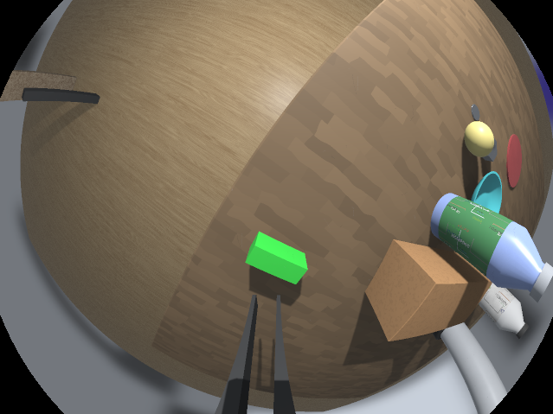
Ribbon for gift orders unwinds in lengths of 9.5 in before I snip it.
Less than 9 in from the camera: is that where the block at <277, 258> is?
Yes.
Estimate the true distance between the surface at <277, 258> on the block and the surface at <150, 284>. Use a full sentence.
A straight line from the surface at <277, 258> on the block to the surface at <150, 284> would be 60.5 in long.
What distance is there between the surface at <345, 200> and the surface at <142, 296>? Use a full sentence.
The straight-line distance between the surface at <345, 200> and the surface at <142, 296> is 72 in.
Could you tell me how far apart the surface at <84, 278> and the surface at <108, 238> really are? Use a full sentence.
The vector from the surface at <84, 278> to the surface at <108, 238> has a length of 51.1 in.
